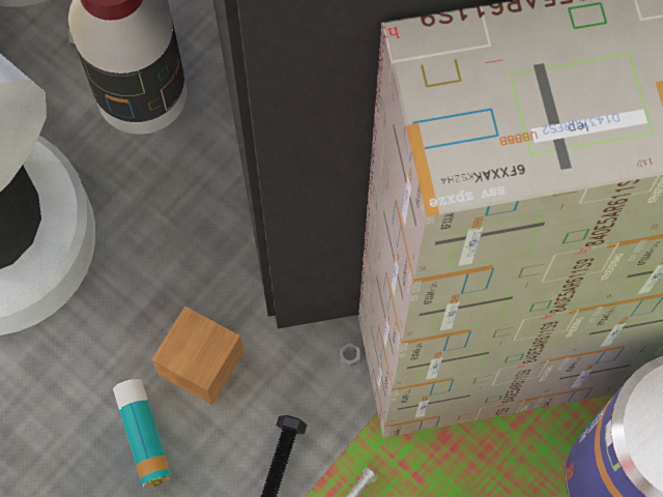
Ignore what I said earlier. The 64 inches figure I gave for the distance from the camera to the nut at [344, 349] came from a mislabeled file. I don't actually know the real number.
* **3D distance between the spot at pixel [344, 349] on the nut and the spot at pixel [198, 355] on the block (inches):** 2.9
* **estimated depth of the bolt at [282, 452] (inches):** 26
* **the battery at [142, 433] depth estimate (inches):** 25.9
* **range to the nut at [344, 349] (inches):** 26.8
